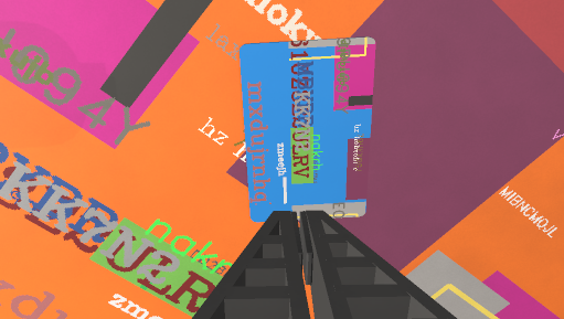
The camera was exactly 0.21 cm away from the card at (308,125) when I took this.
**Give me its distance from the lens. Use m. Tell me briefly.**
0.21 cm can't be right. It looks like about 0.21 m.

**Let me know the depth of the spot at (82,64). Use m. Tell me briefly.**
About 0.19 m from the camera.

